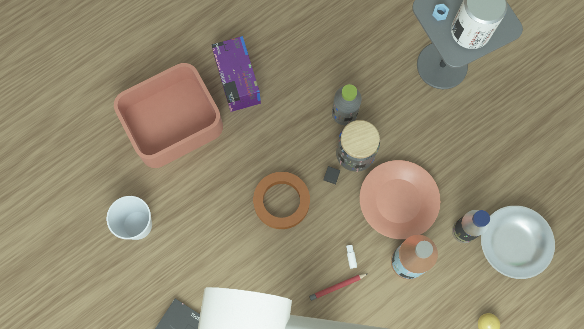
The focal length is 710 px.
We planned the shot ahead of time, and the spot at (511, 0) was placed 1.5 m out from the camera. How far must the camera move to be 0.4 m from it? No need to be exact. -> 1.1 m
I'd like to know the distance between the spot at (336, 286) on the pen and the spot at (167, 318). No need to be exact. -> ~0.3 m
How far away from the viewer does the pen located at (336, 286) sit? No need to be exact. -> ~1.3 m
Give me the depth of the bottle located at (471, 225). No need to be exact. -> ~1.3 m
